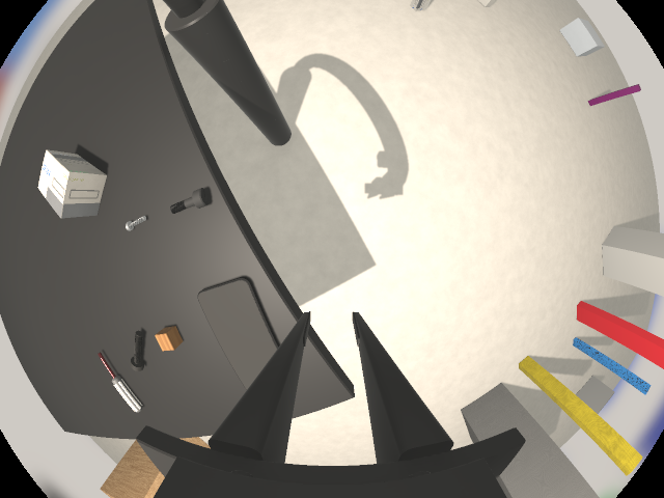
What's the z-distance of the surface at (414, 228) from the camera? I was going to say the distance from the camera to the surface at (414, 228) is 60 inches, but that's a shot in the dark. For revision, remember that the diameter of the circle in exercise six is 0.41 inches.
Approximately 33.6 inches

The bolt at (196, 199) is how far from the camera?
Approximately 7.8 inches

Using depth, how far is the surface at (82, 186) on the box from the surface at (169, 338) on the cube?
Approximately 9.1 inches

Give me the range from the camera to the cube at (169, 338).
Approximately 8.6 inches

